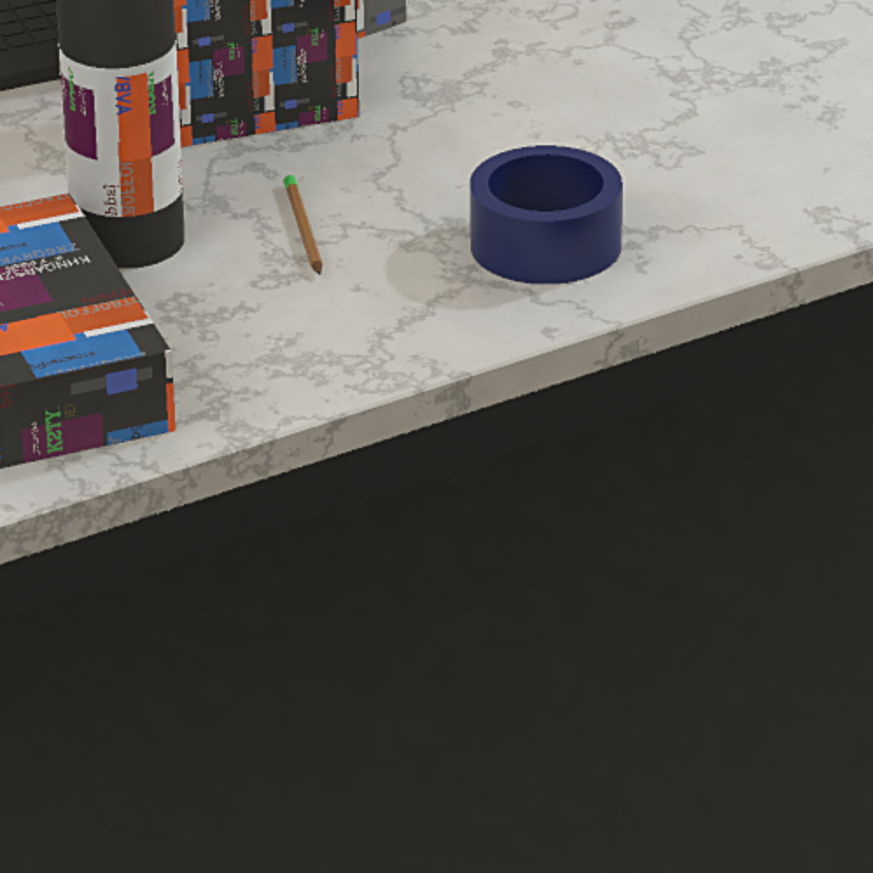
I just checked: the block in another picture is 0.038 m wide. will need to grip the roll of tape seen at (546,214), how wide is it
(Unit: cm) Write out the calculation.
Depth ≈ 316.9 cm
Opposite edges: (471, 215), (621, 215)
Size in the image = 621 - 471 = 150 px
Focal length ≈ 4860 px
True size = depth * size in the image / focal length = 316.9 * 150 / 4860 = 9.8 cm
